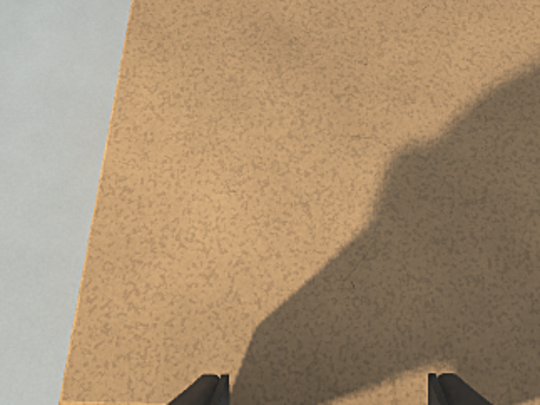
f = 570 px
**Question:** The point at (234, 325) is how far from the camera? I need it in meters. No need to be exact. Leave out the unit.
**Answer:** 0.12

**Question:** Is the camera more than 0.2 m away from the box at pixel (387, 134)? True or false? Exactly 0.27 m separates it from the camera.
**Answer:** true

